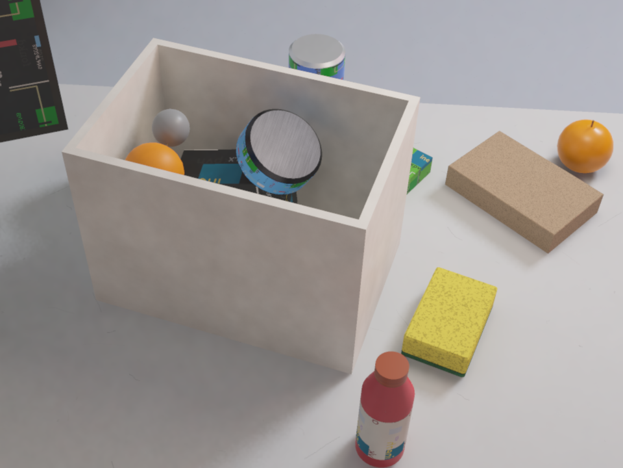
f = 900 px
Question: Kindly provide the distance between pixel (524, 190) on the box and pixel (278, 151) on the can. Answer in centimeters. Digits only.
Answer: 35.5

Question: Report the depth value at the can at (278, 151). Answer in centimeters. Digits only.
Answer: 90.1

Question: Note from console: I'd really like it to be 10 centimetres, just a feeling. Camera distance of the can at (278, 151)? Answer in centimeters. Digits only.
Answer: 90.1

